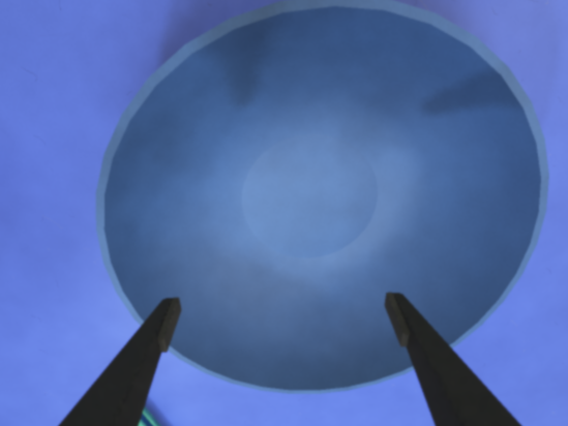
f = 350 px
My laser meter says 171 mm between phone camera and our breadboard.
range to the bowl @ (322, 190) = 185 mm
